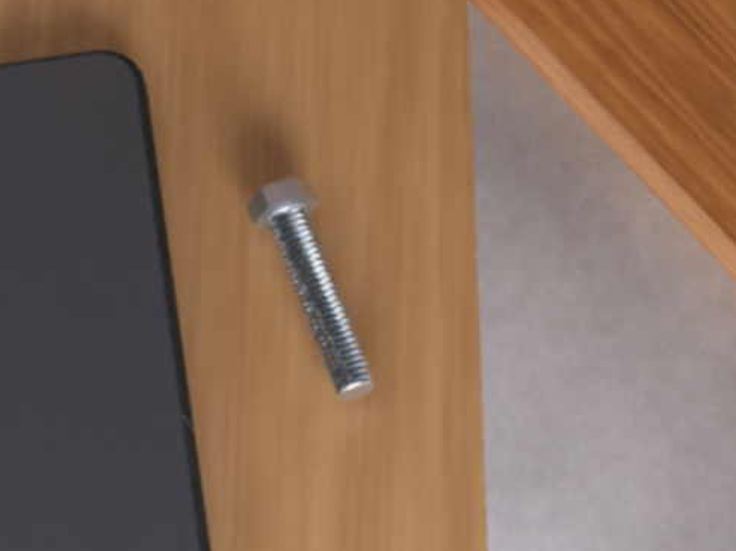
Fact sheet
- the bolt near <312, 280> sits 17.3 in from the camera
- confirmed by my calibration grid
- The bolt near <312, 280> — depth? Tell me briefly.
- The distance between the lens and the bolt near <312, 280> is 17.3 in.
